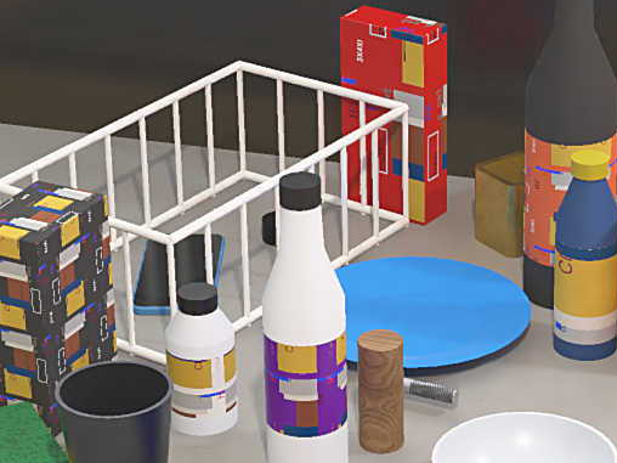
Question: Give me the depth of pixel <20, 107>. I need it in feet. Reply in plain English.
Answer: Looks like 8.3 feet.

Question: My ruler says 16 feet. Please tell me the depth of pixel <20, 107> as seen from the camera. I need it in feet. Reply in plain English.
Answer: Depth: 16 feet.

